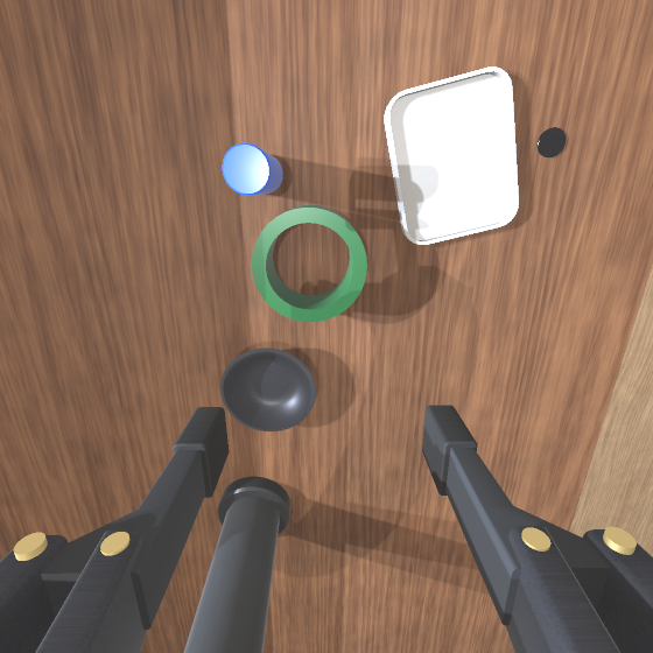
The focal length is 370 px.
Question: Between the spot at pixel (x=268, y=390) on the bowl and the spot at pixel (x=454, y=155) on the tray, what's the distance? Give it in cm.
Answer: 29.9 centimetres

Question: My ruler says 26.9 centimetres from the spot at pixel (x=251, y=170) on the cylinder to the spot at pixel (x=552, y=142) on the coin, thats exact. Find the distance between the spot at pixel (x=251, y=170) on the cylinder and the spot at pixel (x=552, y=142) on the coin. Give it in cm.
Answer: 26.9 centimetres

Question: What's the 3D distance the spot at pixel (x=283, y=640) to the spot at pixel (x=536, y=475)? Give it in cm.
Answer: 45.9 centimetres

